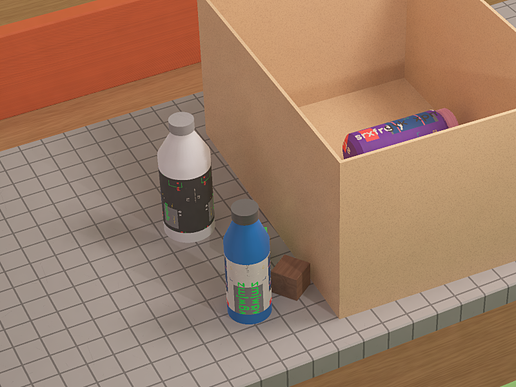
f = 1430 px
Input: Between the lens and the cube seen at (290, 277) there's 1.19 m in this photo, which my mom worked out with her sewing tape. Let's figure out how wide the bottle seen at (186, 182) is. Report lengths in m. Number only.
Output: 0.05
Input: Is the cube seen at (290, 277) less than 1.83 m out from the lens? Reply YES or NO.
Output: YES
